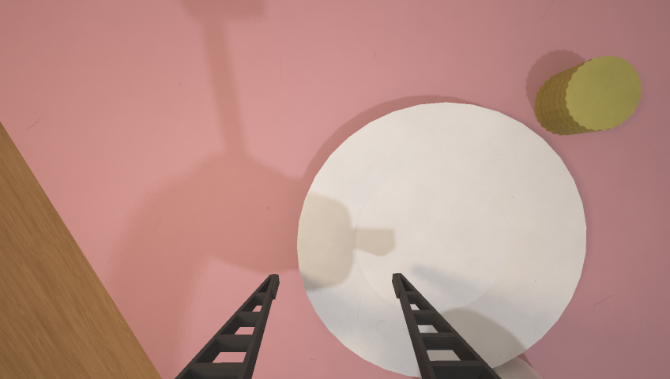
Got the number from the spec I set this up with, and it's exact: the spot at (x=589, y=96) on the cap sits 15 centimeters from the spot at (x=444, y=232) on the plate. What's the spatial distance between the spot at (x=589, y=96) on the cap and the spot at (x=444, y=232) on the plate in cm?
The straight-line distance between the spot at (x=589, y=96) on the cap and the spot at (x=444, y=232) on the plate is 15 centimeters.
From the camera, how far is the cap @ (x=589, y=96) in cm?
The depth at the cap @ (x=589, y=96) is 18 centimeters.
